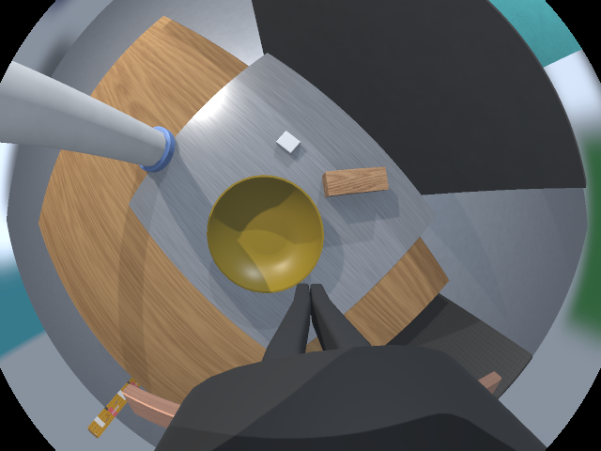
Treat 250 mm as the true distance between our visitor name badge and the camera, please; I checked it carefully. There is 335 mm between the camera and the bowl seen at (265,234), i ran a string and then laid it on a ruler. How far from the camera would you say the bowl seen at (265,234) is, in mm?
335 mm
